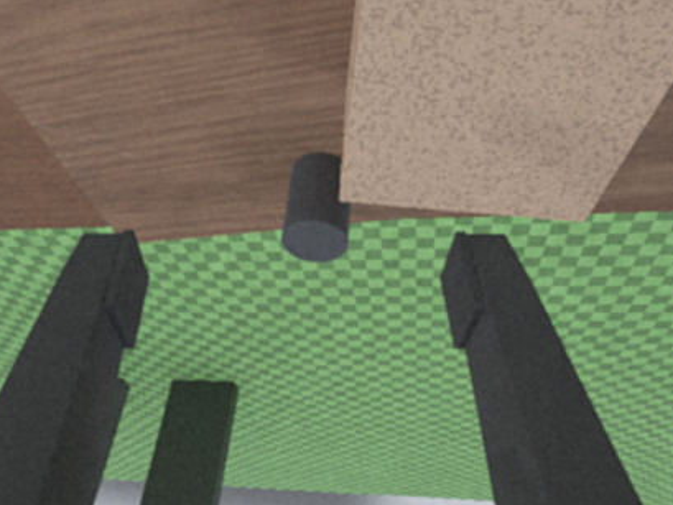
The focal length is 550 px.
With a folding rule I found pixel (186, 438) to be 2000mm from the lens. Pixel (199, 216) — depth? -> 277mm
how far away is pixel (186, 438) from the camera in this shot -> 2000mm
